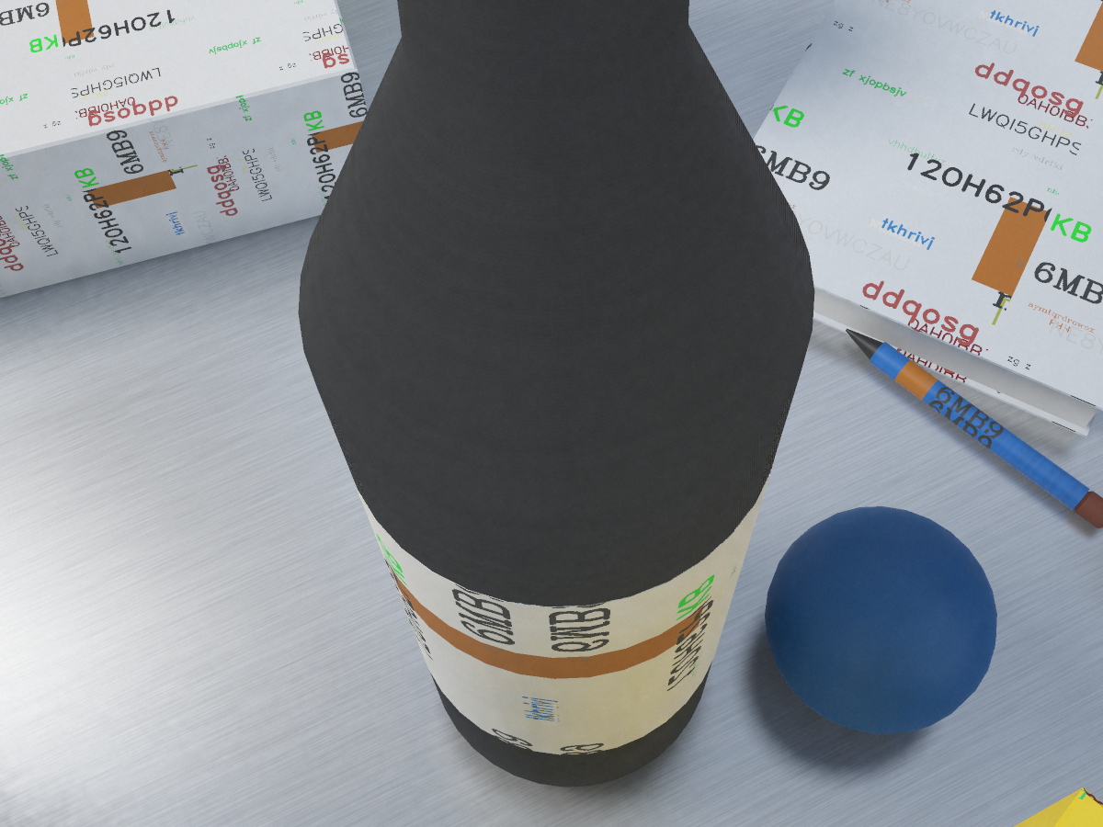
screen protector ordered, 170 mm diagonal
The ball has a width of 55 mm.
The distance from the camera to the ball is 305 mm.
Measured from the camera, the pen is 379 mm away.
